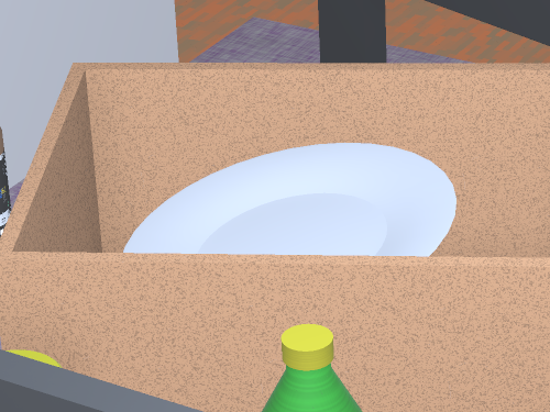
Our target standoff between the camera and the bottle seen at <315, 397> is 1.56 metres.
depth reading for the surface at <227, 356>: 1.54 metres
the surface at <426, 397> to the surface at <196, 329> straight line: 0.16 metres
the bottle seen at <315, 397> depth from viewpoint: 1.35 metres
